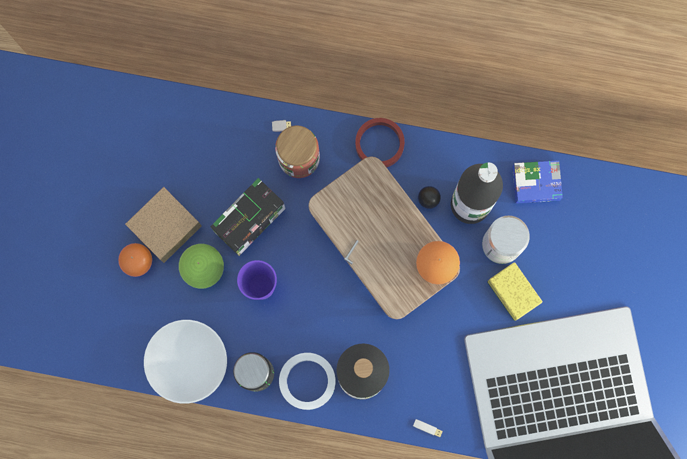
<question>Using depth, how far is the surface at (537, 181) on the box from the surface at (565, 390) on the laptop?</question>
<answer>roughly 0.39 m</answer>
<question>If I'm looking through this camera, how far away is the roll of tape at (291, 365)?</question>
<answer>roughly 2.22 m</answer>
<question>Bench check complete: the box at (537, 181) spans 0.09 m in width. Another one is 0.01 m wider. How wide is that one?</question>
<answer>0.1 m</answer>
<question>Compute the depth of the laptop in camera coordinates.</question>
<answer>roughly 2.29 m</answer>
